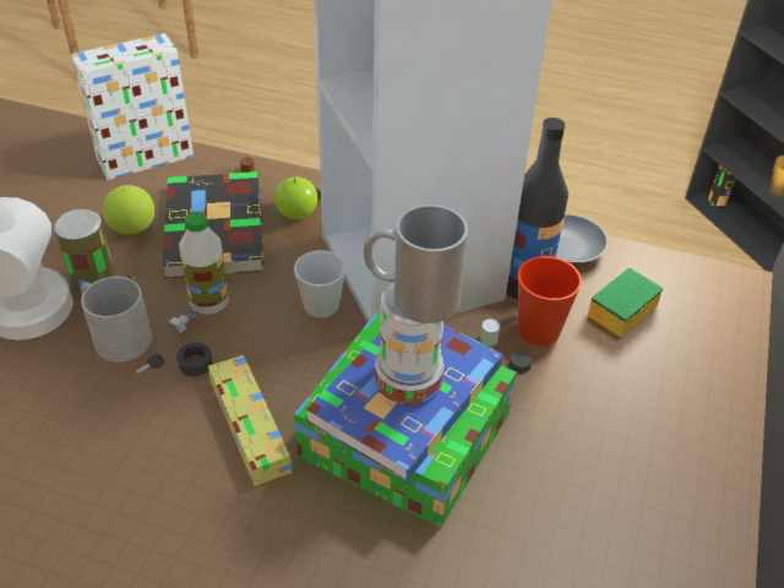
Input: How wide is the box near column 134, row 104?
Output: 6.4 inches
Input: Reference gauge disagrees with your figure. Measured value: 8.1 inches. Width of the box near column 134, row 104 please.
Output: 8.1 inches
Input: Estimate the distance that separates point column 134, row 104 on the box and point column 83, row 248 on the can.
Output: 16.1 inches
